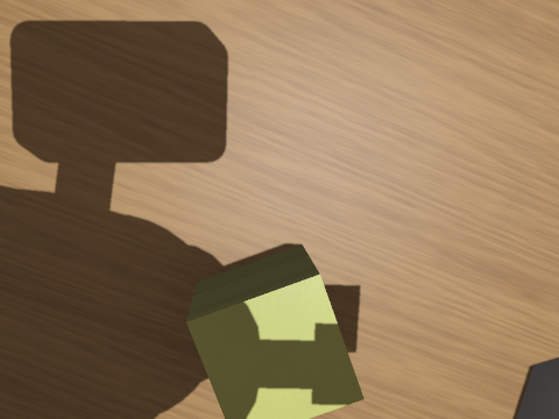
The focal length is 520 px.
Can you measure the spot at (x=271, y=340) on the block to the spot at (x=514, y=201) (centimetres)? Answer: 9.7
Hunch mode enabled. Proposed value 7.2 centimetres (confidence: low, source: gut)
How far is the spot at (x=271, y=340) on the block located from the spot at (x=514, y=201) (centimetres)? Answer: 9.7
